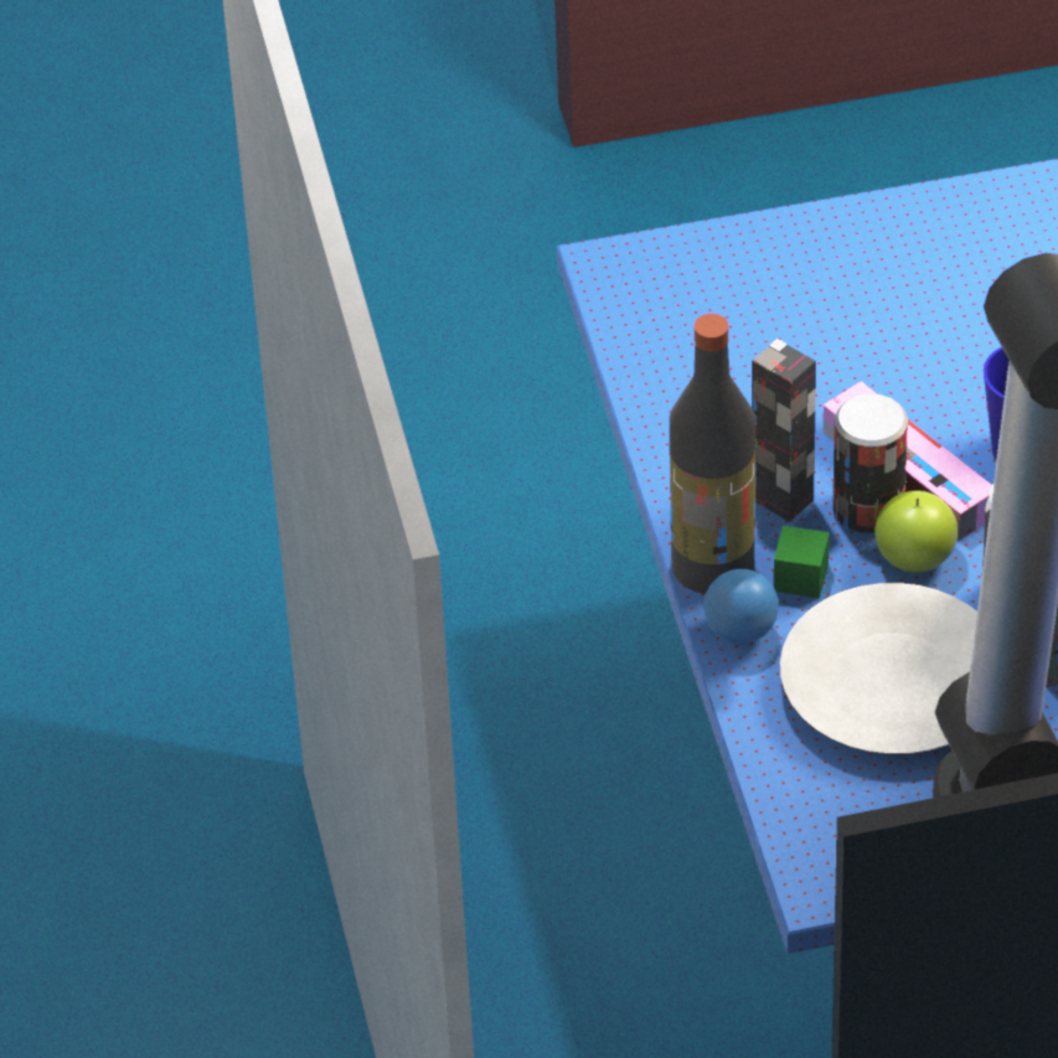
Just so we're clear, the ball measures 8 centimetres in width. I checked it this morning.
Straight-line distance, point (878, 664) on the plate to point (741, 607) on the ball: 17 centimetres.
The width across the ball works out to 8 centimetres.
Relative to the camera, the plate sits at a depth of 513 centimetres.
